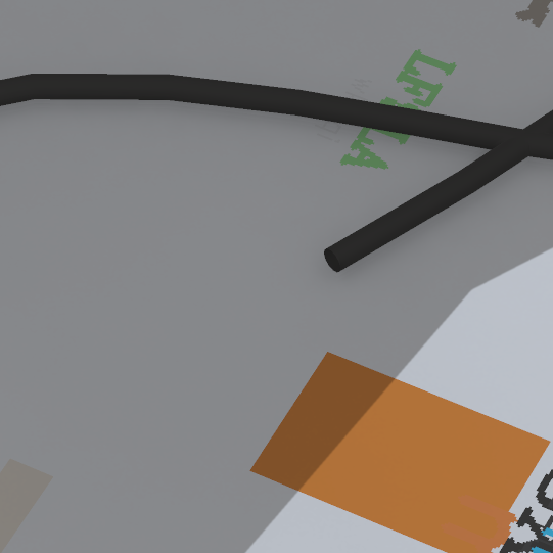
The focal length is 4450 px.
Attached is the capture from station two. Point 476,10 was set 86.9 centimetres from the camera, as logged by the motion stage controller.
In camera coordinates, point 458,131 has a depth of 84.3 centimetres.
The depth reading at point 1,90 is 84.9 centimetres.
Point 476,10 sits 86.9 centimetres from the camera.
